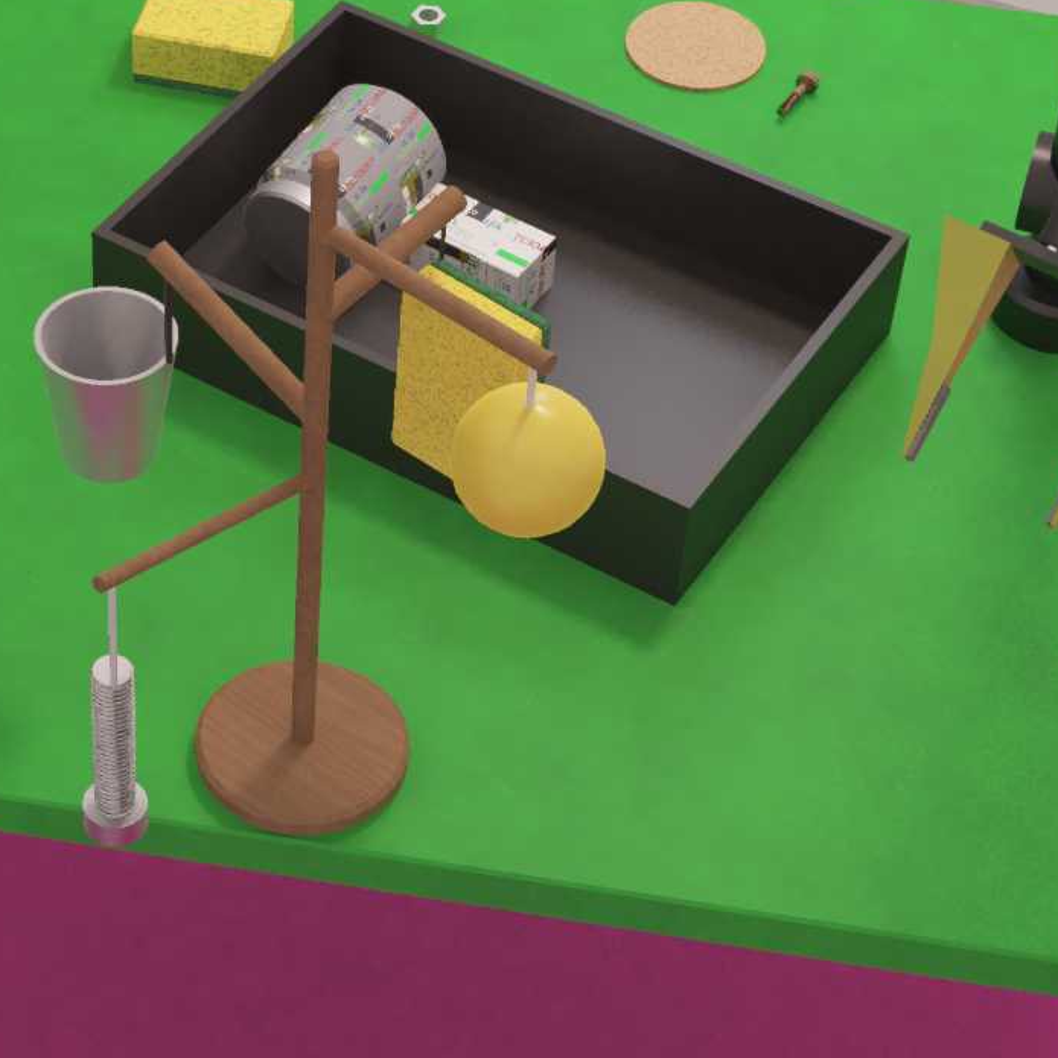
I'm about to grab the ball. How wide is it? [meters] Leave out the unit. 0.07
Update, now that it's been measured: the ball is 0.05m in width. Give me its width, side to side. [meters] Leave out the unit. 0.05
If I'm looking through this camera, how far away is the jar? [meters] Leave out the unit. 1.45
